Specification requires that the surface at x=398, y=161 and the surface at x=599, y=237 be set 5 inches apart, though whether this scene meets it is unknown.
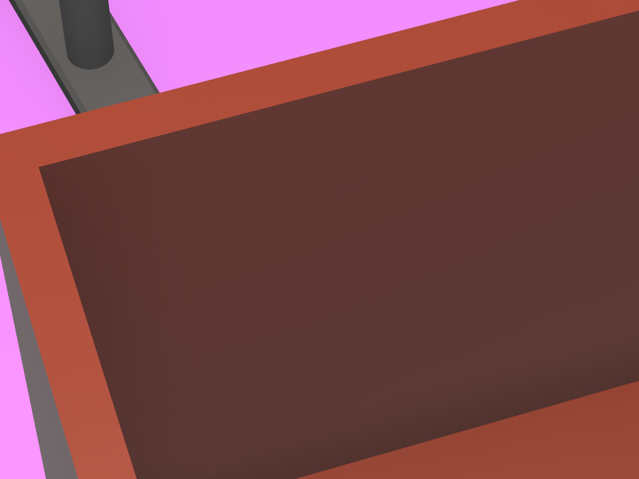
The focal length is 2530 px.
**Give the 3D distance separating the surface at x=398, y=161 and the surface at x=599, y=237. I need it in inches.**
3.9

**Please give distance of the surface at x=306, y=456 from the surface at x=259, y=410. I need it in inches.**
1.7

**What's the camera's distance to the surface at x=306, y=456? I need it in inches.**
33.7

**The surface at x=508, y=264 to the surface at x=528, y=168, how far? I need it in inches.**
2

